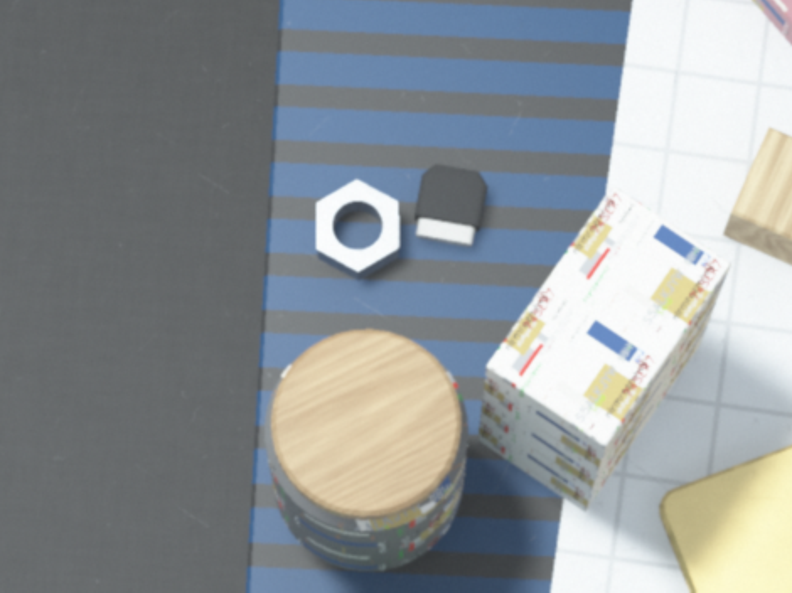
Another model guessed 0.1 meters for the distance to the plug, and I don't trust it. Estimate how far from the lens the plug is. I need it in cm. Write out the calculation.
Real size ~ 3.0 cm
Edges: (419, 199), (482, 210)
Size in pixels = sqrt((482 - 419)**2 + (210 - 199)**2) = 64 px
Focal length ~ 3610 px
Distance from the camera = focal length * real size / size in pixels = 3610 * 3.0 / 64 = 169.2 cm
